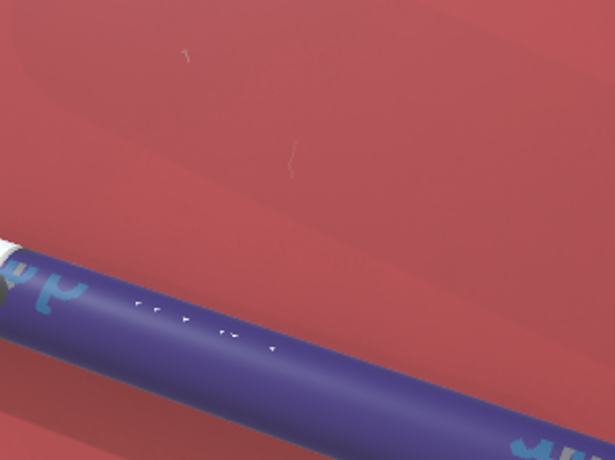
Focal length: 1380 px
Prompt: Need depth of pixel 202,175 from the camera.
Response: 0.215 m.

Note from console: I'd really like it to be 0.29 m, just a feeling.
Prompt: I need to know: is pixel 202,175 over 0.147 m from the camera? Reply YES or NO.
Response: YES.

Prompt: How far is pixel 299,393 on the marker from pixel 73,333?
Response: 0.035 m.

